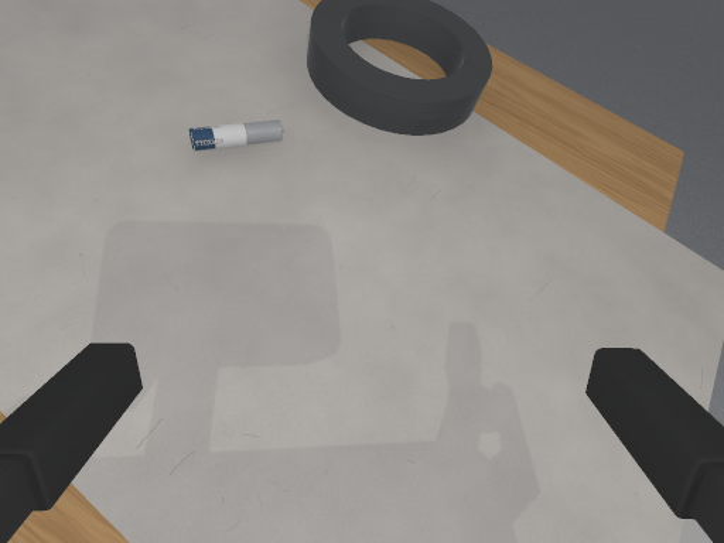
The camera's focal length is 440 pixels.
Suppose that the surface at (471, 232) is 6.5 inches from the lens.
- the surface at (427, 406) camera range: 5 inches.
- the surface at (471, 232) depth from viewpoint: 6.5 inches.
